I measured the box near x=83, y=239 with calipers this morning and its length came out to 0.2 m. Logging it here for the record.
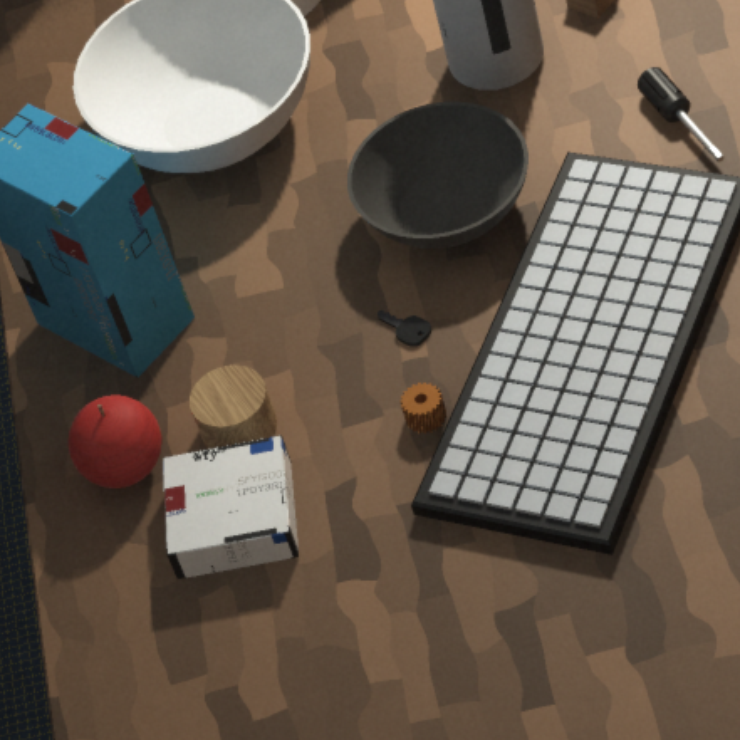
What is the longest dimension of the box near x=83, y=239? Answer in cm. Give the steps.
Real span ≈ 20.0 cm, as given
Answer: 20.0 cm
